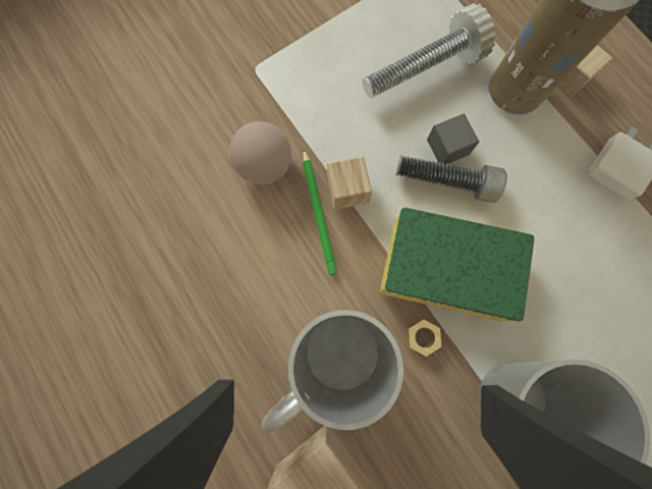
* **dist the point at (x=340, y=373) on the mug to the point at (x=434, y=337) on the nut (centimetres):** 8
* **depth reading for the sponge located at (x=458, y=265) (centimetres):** 31
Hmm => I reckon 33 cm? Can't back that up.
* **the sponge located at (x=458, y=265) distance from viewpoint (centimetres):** 31
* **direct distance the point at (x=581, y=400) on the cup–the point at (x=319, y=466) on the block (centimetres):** 19
